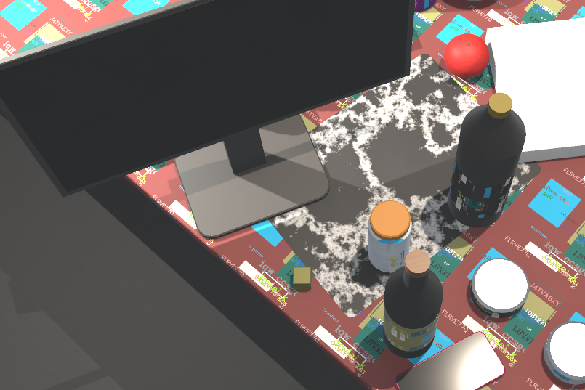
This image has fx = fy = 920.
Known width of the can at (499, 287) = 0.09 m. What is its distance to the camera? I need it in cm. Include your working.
Real size = 9.0 cm, as given
Endpoints: (470, 287), (529, 287)
Apparent size = 529 - 470 = 59 px
Distance = focal length * real size / apparent size = 920 * 9.0 / 59 = 140.3 cm
